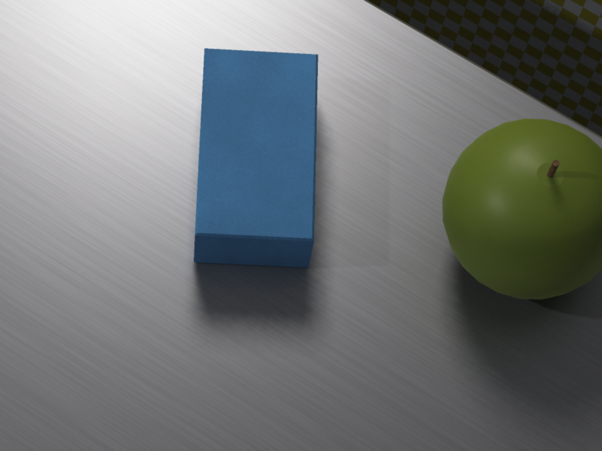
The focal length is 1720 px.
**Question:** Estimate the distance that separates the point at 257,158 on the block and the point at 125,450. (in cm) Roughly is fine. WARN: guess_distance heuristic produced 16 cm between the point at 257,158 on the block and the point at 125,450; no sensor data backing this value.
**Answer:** 12

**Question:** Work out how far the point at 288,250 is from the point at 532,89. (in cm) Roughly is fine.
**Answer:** 62

